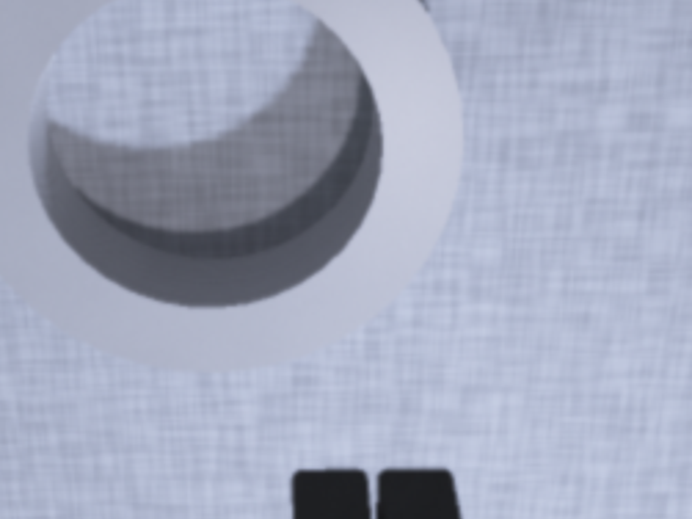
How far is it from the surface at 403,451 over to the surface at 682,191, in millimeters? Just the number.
99
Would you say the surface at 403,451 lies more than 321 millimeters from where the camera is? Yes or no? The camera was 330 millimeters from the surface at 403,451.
yes
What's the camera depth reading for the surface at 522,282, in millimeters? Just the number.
307
